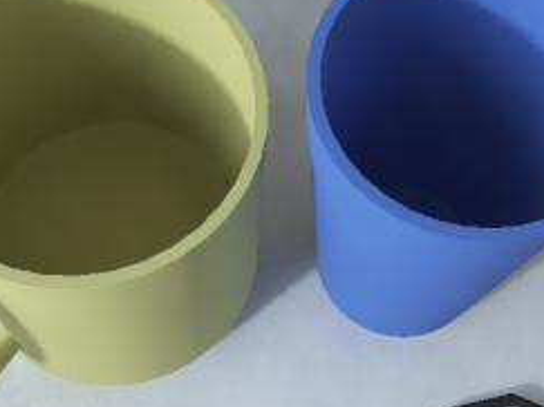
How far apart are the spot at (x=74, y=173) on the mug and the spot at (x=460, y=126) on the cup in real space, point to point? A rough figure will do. It's about 5 inches.
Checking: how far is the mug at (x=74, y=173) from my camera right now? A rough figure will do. The mug at (x=74, y=173) sits about 14 inches away.
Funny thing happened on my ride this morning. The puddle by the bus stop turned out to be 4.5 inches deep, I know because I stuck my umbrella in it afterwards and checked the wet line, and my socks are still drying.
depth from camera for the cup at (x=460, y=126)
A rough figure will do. It's about 12 inches away.
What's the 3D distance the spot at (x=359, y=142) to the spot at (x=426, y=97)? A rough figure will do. It's about 1 inch.
